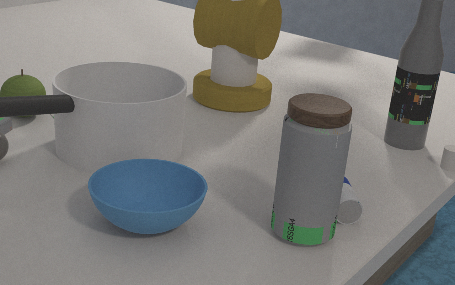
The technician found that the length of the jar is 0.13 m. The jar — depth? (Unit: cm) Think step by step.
True size = 13.0 cm (as stated)
Edges: (297, 245), (322, 94)
Apparent size = √((322 - 297)² + (245 - 94)²) = 153 px
Focal length ≈ 660 px
Distance from the camera = focal length × true size / apparent size = 660 × 13.0 / 153 = 56.1 cm
